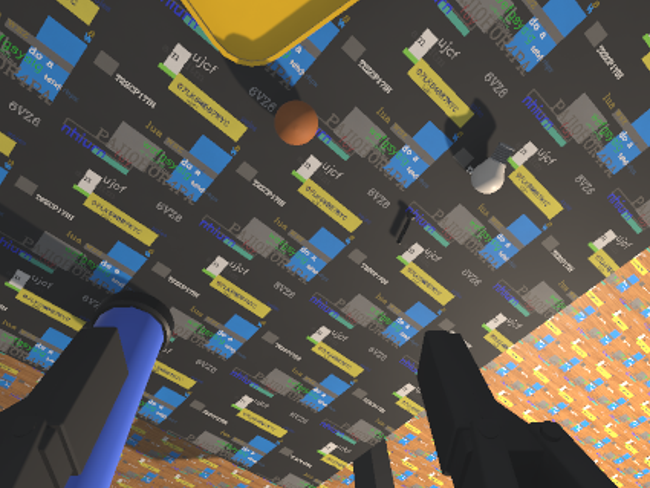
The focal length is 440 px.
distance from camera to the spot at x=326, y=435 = 64.6 cm
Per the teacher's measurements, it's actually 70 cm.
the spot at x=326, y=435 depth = 70 cm
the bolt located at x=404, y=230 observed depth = 51 cm
